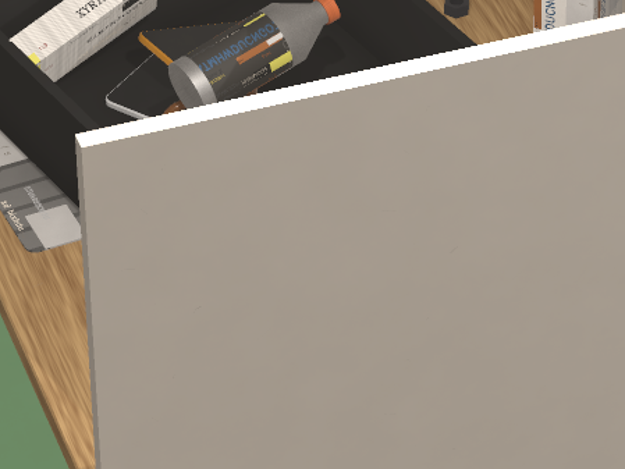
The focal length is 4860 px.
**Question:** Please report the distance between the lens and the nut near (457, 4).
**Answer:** 521 centimeters

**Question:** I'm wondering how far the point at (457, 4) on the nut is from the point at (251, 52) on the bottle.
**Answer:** 38 centimeters

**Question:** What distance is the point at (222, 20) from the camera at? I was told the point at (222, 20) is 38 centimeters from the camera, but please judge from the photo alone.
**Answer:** 519 centimeters

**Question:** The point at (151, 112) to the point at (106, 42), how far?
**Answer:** 9 centimeters

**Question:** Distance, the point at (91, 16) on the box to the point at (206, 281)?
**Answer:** 68 centimeters

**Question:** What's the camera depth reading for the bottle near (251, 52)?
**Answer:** 491 centimeters

